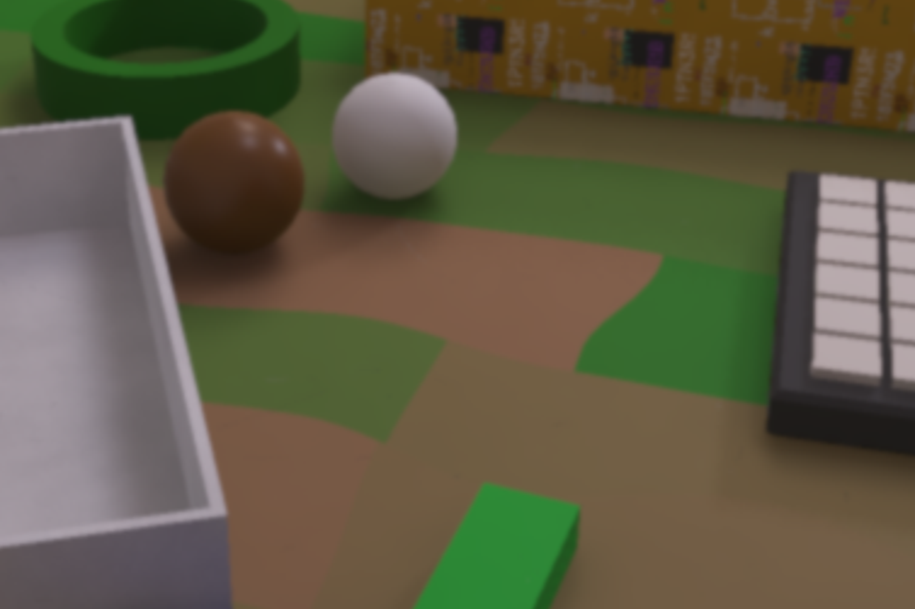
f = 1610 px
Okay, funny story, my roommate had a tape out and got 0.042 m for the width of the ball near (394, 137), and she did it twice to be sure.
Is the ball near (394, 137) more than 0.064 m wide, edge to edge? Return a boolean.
false
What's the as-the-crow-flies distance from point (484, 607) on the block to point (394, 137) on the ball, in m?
about 0.217 m
